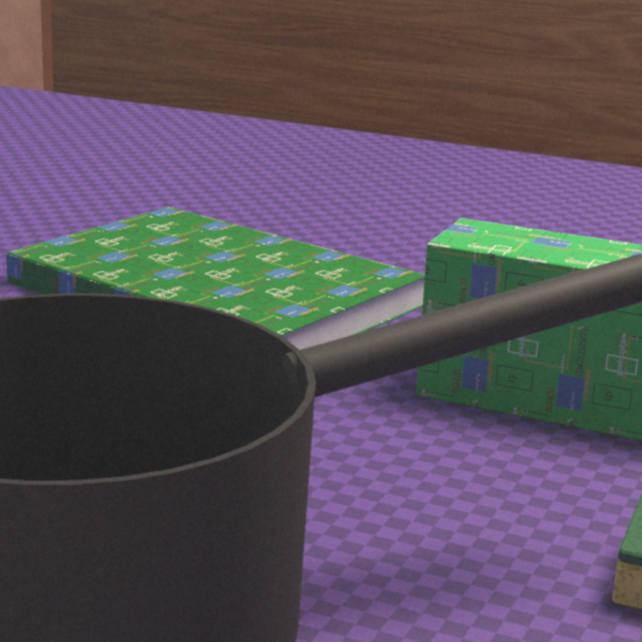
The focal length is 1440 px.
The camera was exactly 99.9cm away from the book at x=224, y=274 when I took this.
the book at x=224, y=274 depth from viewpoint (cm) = 99.9
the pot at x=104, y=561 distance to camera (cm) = 50
